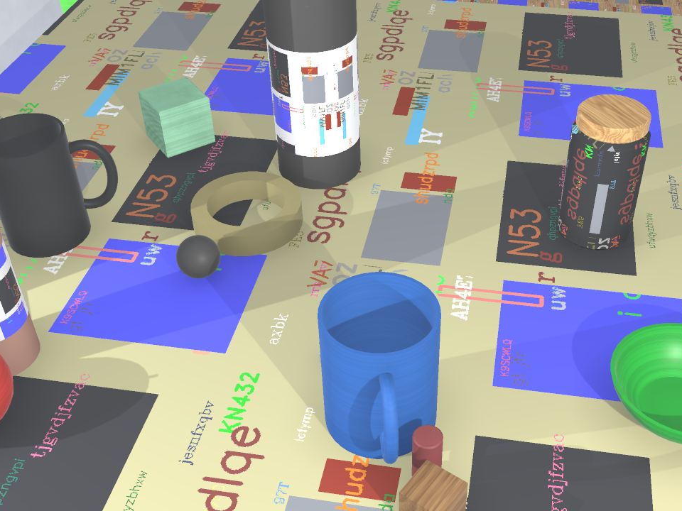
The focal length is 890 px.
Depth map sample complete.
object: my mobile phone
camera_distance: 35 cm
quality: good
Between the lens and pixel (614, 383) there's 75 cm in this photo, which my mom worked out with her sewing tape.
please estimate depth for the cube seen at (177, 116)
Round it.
About 110 cm.
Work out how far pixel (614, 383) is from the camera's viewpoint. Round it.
75 cm.
